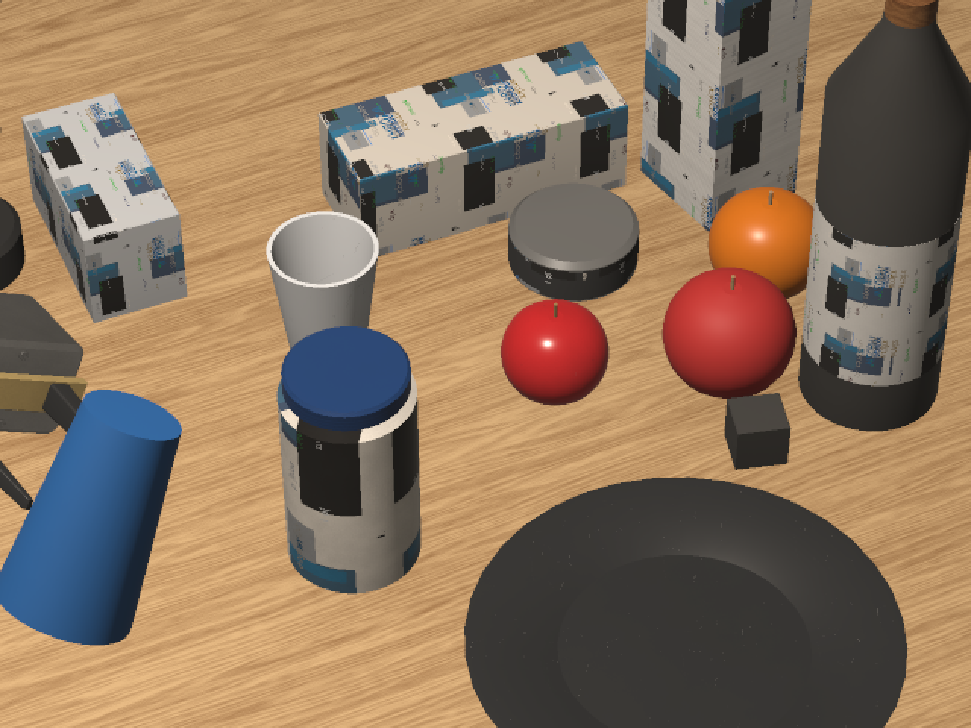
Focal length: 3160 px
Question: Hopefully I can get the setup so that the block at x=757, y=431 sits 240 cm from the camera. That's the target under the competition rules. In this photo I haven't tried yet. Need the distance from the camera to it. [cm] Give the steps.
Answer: Actual size ≈ 4.1 cm
Edges: (726, 435), (789, 427)
Size in pixels = √((789 − 726)² + (435 − 427)²) = 64 px
Distance from the camera = focal length × actual size ÷ size in pixels = 3160 × 4.1 ÷ 64 = 202.4 cm
